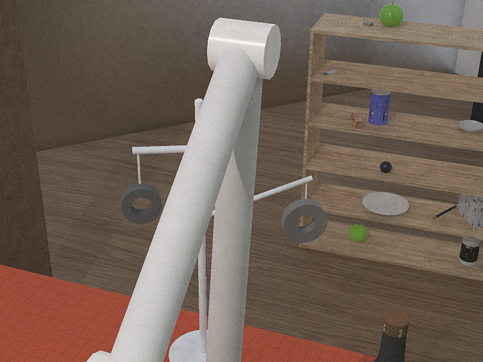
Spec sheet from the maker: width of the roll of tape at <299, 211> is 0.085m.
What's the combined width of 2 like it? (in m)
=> 0.17m
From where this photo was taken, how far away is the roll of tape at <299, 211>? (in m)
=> approx. 1.449m
